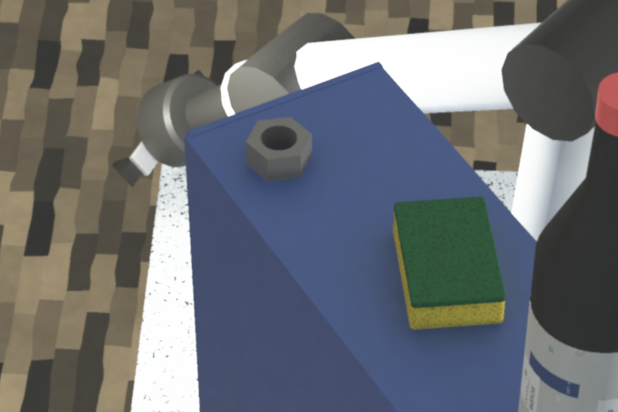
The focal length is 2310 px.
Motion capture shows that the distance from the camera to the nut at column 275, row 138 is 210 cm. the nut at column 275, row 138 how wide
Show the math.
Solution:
Depth = 210.0 cm (as stated)
Endpoints: (246, 149), (311, 149)
Span in pixels = 311 − 246 = 65 px
Real span = depth × span in pixels / focal length = 210.0 × 65 / 2310 = 5.9 cm
